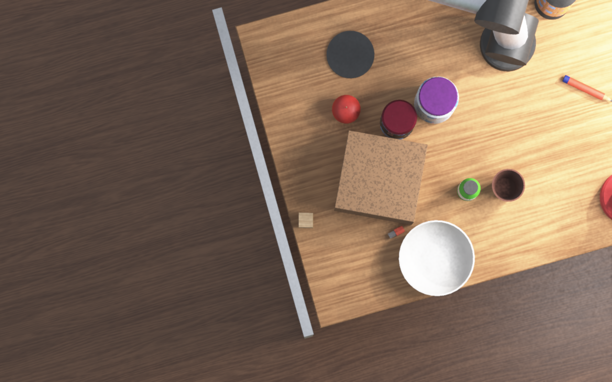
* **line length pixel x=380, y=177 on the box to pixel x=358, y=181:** 0.05 m
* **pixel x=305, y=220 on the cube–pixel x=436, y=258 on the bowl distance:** 0.29 m
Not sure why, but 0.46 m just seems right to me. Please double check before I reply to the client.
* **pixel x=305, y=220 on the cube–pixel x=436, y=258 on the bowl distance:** 0.29 m
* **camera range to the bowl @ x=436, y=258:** 4.21 m
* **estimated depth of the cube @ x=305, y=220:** 4.19 m
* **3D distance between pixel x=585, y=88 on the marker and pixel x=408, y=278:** 0.56 m
